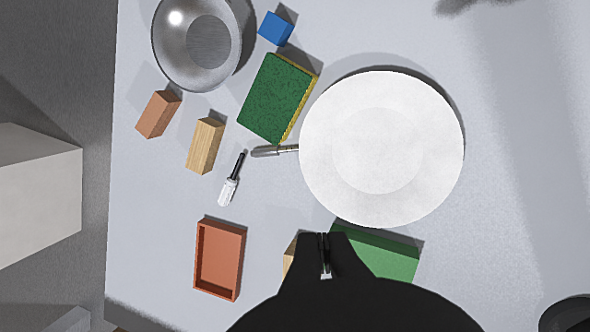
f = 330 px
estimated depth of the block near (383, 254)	41cm
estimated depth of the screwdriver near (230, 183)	47cm
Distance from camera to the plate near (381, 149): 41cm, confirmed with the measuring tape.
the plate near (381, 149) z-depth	41cm
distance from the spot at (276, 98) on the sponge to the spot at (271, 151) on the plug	8cm
